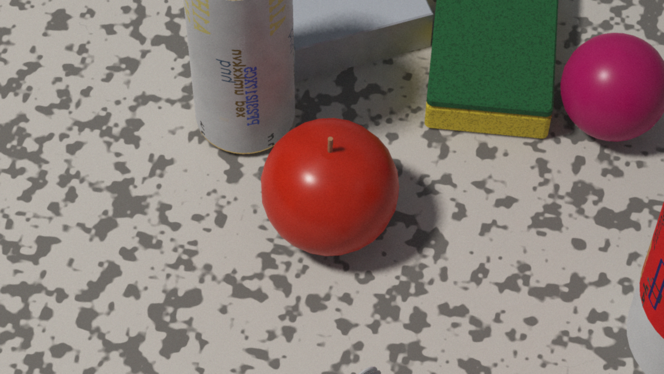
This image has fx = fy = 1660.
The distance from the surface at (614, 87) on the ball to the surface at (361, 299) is 16.7 cm.
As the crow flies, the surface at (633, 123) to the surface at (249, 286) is 21.3 cm.
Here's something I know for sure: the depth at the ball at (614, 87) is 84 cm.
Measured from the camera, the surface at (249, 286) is 83.3 cm away.
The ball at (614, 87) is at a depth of 84 cm.
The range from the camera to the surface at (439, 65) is 87.7 cm.
